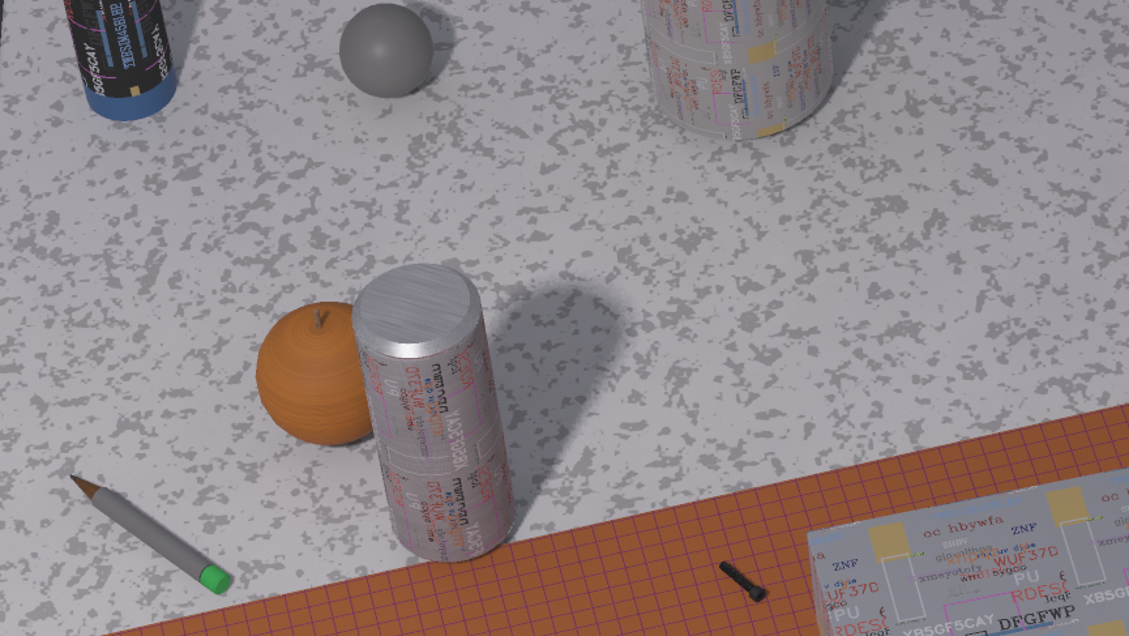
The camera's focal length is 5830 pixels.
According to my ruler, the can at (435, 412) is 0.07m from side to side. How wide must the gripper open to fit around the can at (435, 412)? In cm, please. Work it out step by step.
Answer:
Real size ≈ 7.0 cm, as given
There's nothing to calculate: the width is 7.0 cm.
